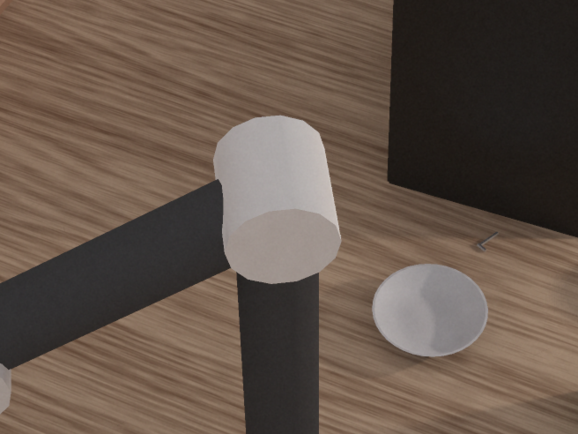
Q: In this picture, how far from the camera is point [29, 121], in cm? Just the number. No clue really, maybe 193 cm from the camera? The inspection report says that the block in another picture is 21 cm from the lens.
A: 231
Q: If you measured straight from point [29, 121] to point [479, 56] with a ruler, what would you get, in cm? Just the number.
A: 68
